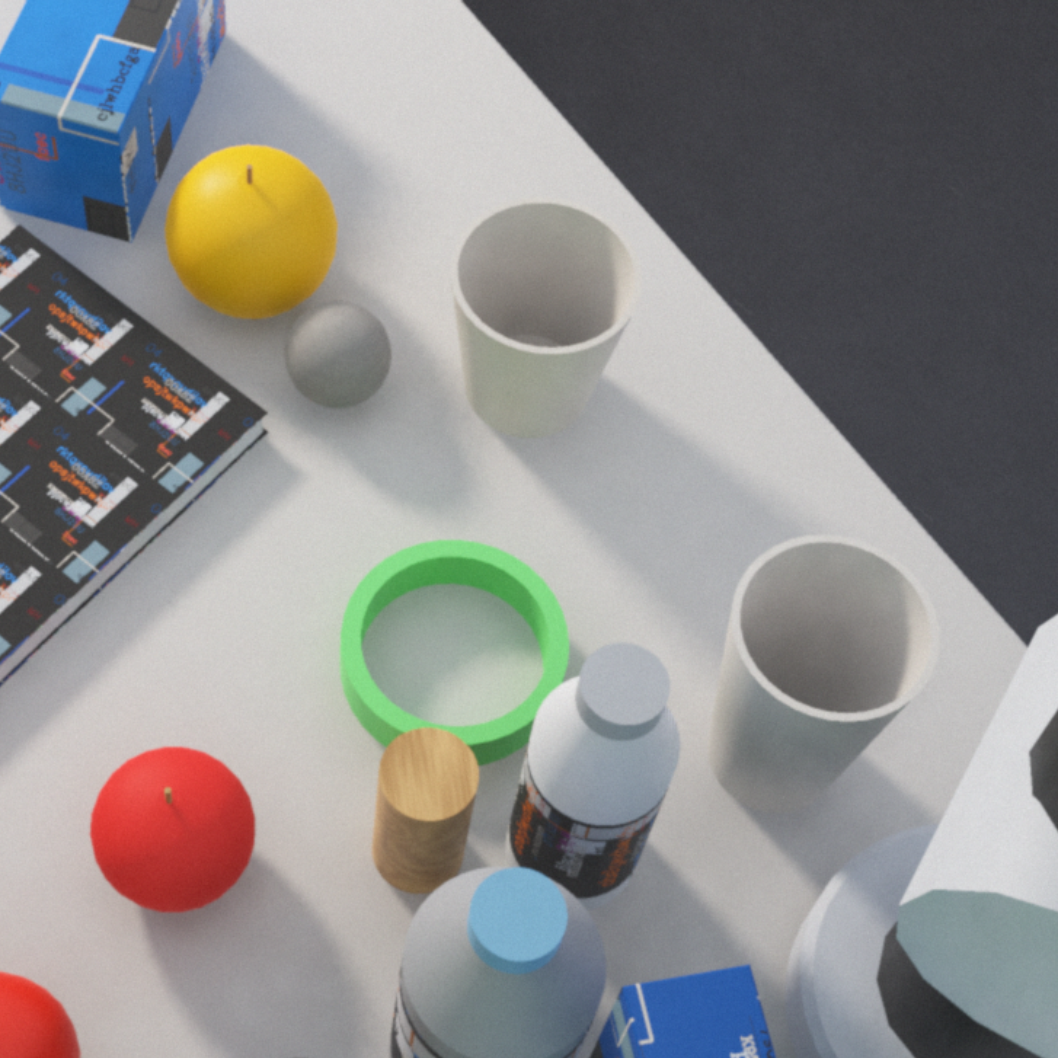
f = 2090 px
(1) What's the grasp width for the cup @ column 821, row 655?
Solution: 72 mm
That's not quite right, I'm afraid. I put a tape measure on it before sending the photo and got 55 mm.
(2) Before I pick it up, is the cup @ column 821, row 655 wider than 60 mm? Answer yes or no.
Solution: no
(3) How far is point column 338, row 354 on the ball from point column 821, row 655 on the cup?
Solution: 181 mm
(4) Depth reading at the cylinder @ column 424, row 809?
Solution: 575 mm
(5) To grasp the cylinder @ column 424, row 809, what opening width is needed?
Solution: 26 mm
